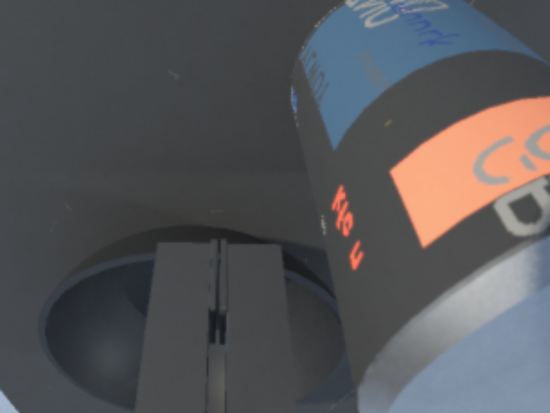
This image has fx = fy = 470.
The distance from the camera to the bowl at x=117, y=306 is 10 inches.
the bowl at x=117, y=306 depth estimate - 10 inches
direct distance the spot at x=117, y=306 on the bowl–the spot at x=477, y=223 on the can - 8.9 inches
